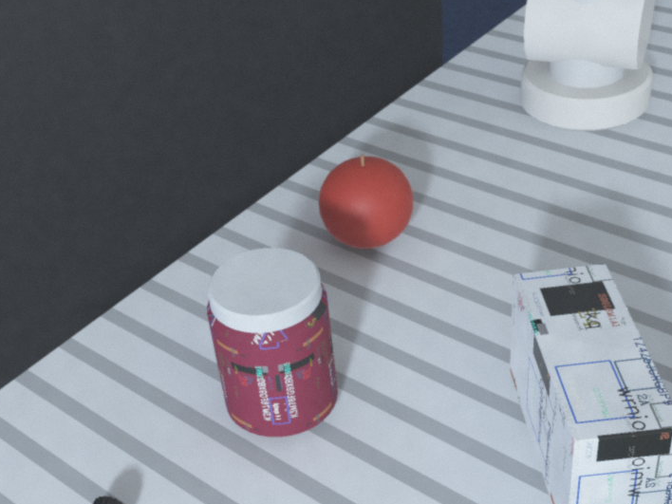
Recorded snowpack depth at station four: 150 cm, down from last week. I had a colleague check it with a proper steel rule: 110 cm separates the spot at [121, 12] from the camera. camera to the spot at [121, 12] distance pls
110 cm
